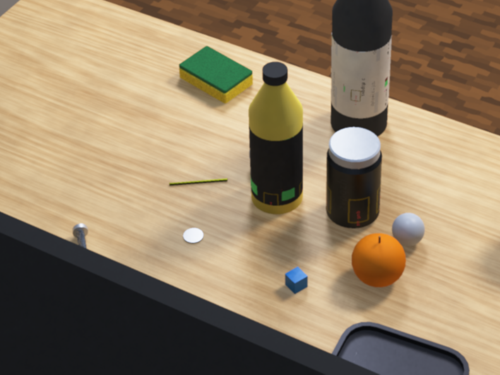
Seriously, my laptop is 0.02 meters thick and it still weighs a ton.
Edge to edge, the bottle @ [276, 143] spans 0.06 meters.
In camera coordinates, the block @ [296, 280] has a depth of 1.64 meters.
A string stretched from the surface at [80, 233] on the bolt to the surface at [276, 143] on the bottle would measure 0.27 meters.
